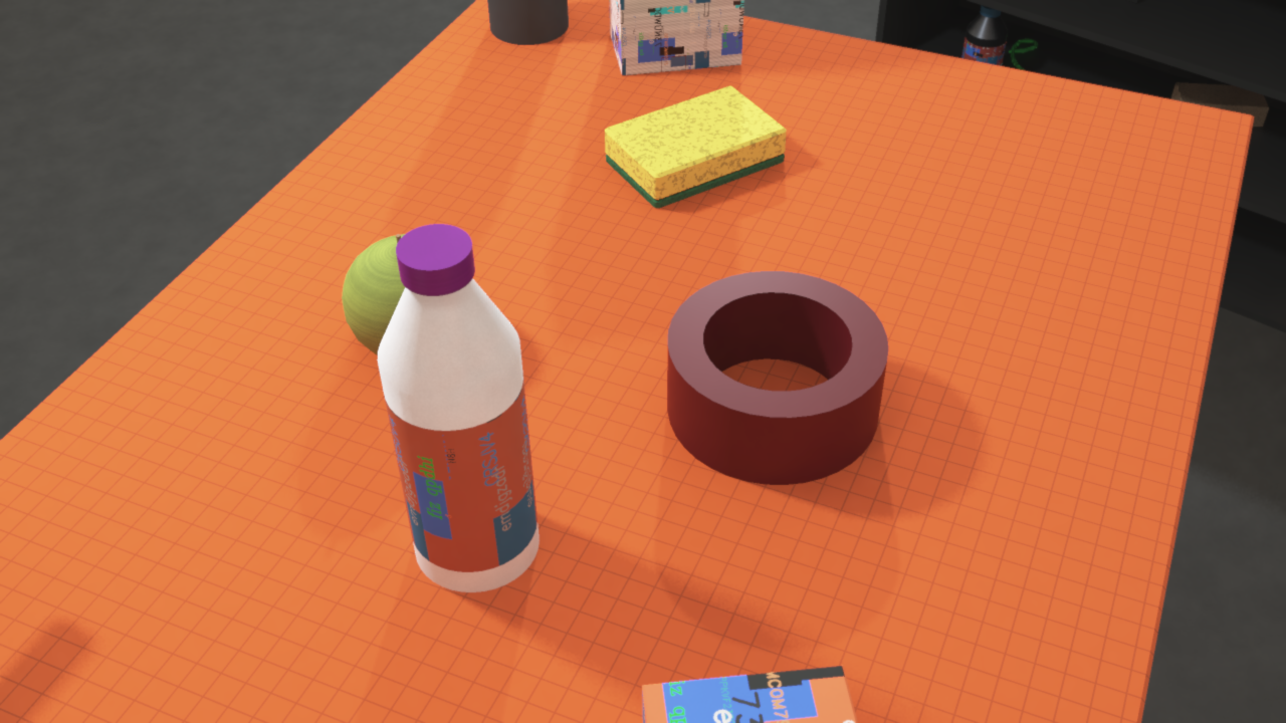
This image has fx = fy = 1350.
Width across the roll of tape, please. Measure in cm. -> 10.7 centimetres.
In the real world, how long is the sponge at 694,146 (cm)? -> 10.7 centimetres.
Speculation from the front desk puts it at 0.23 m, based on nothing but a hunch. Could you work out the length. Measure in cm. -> 10.7 centimetres.
